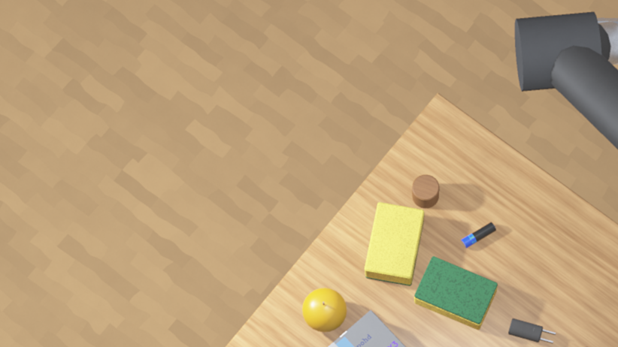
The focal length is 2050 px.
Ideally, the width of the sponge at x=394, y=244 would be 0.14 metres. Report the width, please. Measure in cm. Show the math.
Distance ≈ 282.6 cm
Endpoints: (371, 239), (418, 248)
Size in the image = √((418 − 371)² + (248 − 239)²) = 48 px
Real size = distance × size in the image ÷ focal length = 282.6 × 48 ÷ 2050 = 6.6 cm
